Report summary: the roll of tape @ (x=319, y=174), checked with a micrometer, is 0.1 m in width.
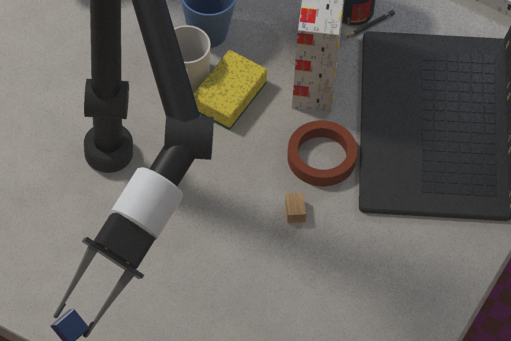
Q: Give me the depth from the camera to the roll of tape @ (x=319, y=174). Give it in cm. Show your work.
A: Physical size = 10.0 cm (as stated)
Opposite edges: (287, 153), (356, 153)
Size in the image = 356 - 287 = 69 px
Focal length ≈ 2240 px
Depth = focal length * physical size / size in the image = 2240 * 10.0 / 69 = 324.6 cm
